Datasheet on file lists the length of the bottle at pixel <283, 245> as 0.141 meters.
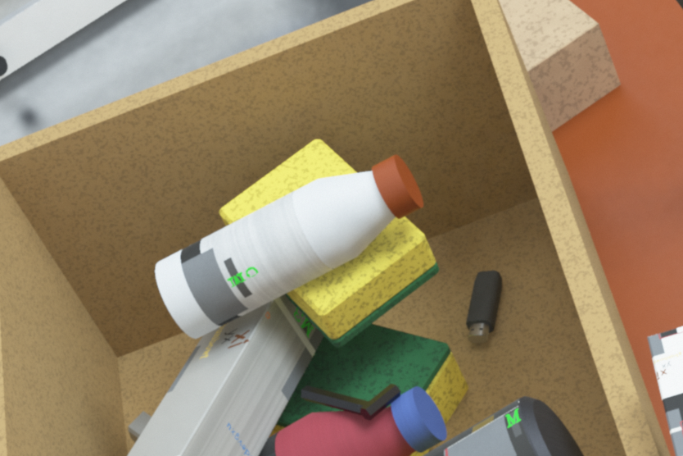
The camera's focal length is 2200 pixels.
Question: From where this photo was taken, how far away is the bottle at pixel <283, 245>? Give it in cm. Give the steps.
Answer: True span ≈ 14.1 cm (your figure)
Opposite edges: (166, 305), (414, 178)
Span in the image = sqrt((414 - 166)^2 + (305 - 178)^2) = 279 px
Depth = focal length * true span / span in the image = 2200 * 14.1 / 279 = 111.2 cm
